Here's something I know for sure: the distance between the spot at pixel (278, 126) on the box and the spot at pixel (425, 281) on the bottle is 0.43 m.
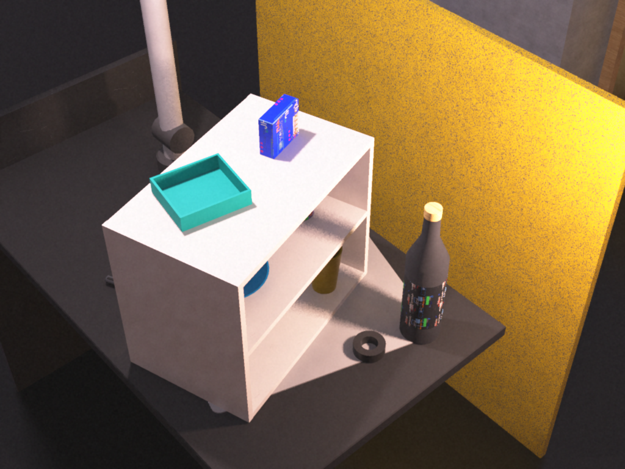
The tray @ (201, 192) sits 1.79 m from the camera.
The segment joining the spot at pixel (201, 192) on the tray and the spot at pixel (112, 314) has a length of 0.47 m.
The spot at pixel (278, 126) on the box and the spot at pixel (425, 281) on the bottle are 0.43 m apart.
